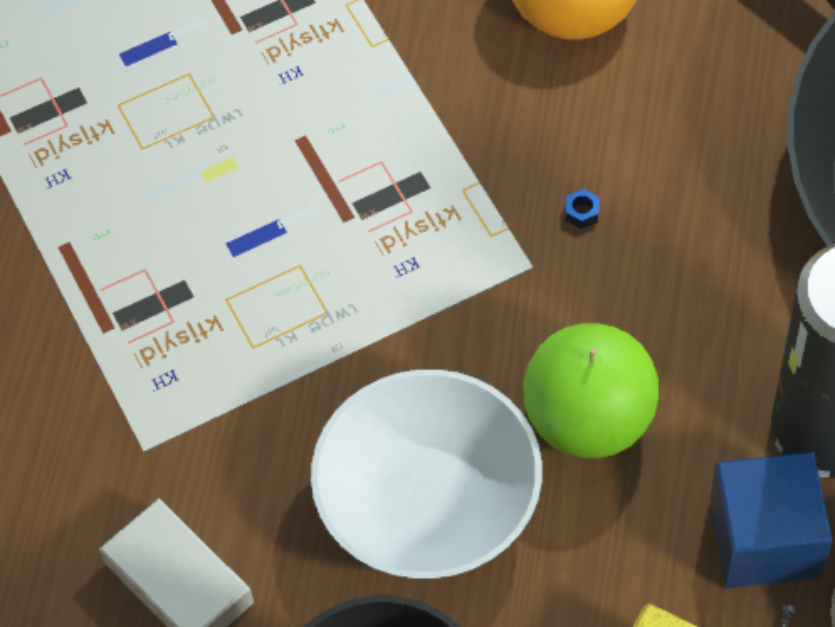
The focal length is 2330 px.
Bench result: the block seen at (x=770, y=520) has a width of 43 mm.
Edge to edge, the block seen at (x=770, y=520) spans 43 mm.
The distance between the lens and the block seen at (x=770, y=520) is 858 mm.
